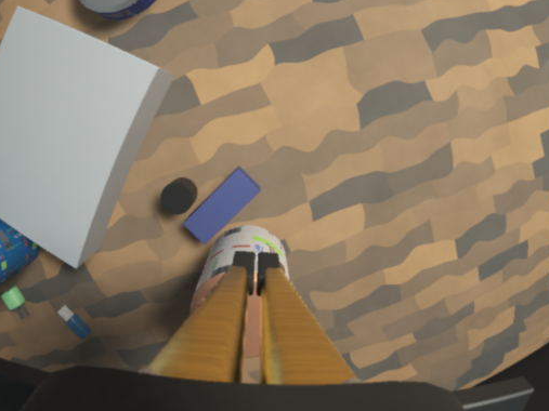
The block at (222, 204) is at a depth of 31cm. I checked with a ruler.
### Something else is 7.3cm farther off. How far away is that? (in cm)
38.3

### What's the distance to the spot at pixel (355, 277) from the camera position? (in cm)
35.5

